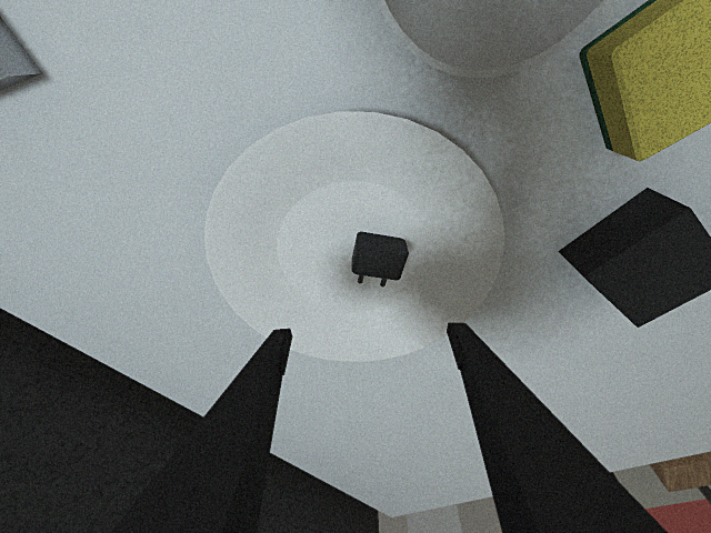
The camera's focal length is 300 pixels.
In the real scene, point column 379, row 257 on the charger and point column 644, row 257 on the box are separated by 0.183 m, point to point.
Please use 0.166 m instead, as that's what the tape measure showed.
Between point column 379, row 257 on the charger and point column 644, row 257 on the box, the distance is 0.166 m.
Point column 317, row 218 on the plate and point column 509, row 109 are 0.131 m apart.
